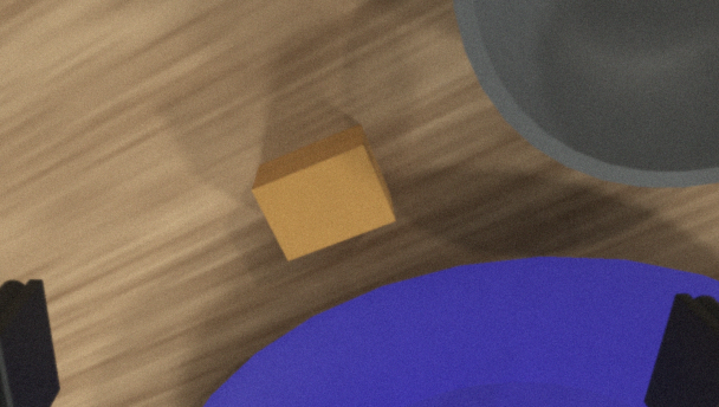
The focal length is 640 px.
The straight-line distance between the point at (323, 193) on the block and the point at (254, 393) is 0.054 metres.
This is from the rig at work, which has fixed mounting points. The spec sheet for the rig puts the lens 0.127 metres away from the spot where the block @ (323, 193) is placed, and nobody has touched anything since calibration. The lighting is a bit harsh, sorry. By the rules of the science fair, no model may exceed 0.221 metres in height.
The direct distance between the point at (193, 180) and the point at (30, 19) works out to 0.046 metres.
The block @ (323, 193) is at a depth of 0.127 metres.
